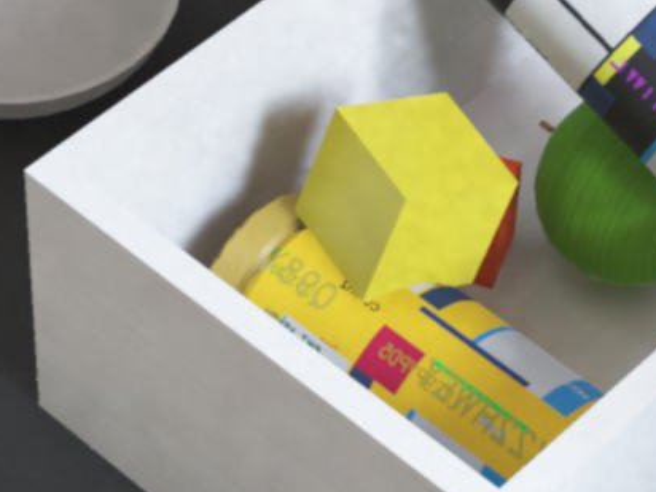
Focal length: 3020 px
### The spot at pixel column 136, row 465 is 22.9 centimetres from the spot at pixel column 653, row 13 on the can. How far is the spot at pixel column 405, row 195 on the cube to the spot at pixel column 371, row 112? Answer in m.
0.04 m

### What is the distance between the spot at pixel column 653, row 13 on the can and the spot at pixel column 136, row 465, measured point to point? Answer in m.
0.229 m

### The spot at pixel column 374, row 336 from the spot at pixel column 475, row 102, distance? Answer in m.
0.184 m

